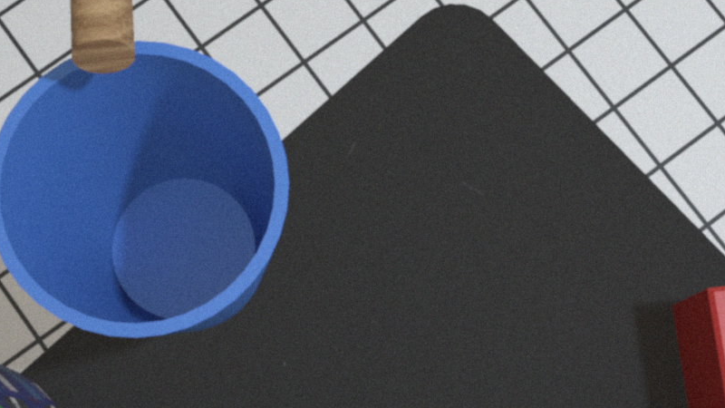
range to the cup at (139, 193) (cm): 38
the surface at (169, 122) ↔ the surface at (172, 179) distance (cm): 4
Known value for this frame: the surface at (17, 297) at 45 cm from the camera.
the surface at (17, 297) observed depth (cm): 45
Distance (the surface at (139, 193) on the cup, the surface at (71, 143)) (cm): 6
